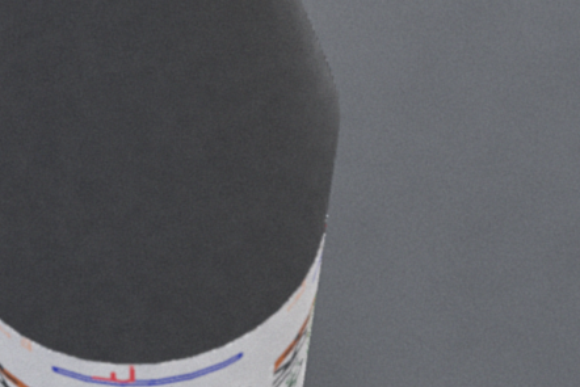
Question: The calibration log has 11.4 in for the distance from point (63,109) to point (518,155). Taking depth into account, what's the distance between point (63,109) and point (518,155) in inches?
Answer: 11.4 in.

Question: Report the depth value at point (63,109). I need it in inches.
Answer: 8.2 in.

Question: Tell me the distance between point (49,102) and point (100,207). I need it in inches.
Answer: 0.8 in.

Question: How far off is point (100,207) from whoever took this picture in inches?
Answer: 8.6 in.

